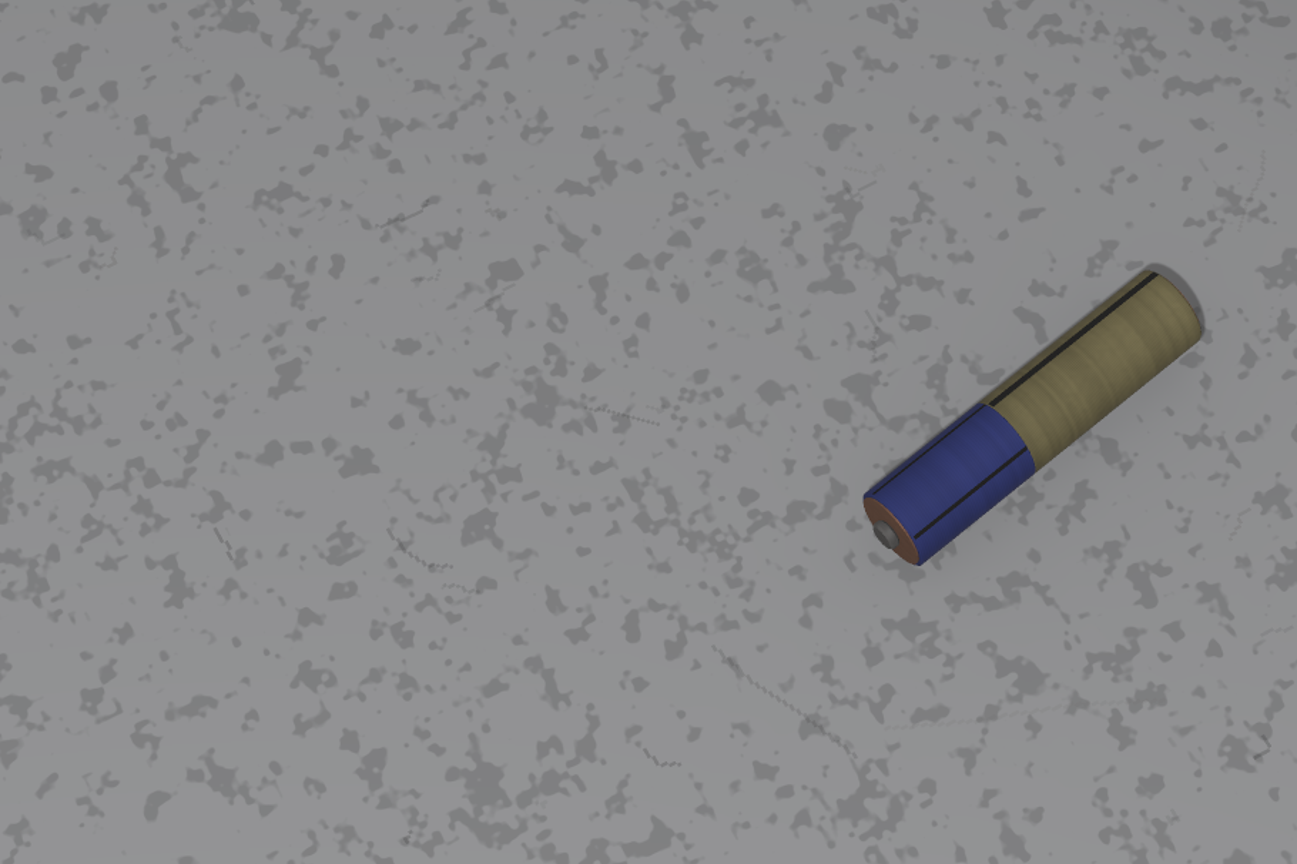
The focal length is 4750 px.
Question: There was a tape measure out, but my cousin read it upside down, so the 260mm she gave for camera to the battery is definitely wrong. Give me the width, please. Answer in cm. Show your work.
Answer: Distance ≈ 54.6 cm
Endpoints: (1003, 383), (1059, 452)
Size in pixels = √((1059 − 1003)² + (452 − 383)²) = 89 px
True size = distance × size in pixels ÷ focal length = 54.6 × 89 ÷ 4750 = 1.0 cm
